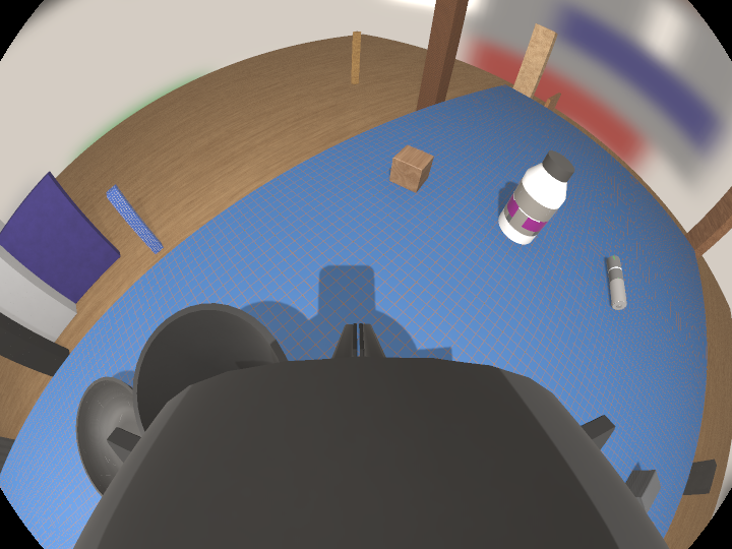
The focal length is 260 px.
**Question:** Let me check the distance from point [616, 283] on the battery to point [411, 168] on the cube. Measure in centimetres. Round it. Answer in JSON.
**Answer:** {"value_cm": 28}

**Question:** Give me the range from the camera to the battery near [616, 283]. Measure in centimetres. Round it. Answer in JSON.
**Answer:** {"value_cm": 22}

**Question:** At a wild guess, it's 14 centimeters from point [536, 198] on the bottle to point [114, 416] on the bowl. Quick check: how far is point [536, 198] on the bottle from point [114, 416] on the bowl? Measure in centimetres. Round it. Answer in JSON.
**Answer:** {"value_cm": 43}

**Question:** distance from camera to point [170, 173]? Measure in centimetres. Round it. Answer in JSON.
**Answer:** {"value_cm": 144}

